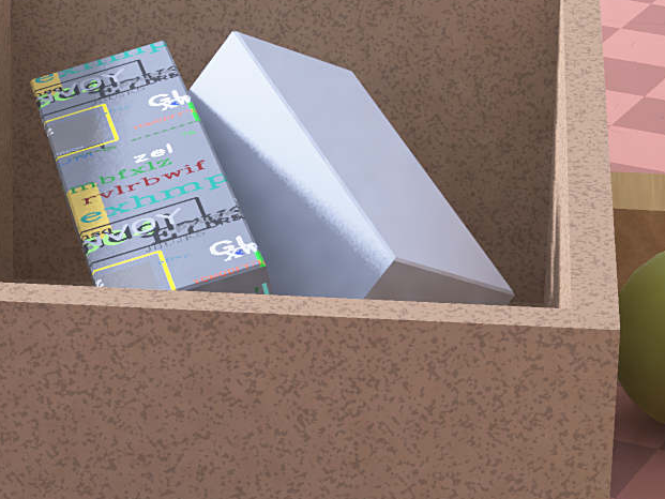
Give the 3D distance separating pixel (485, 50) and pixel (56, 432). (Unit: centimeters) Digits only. 30.6
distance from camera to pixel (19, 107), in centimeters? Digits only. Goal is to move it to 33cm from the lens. 108.8
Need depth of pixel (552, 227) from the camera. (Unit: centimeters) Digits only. 103.7
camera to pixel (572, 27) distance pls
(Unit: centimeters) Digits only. 100.2
